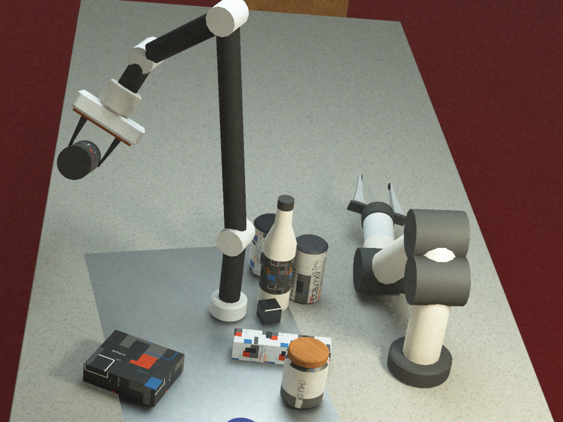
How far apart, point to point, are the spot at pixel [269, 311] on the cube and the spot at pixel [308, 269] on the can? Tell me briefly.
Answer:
Close to 0.11 meters.
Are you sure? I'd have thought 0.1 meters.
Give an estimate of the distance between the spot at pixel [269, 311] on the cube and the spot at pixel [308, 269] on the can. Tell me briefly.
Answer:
Somewhere around 0.11 meters.
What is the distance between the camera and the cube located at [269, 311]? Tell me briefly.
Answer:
The camera is 2.27 meters from the cube located at [269, 311].
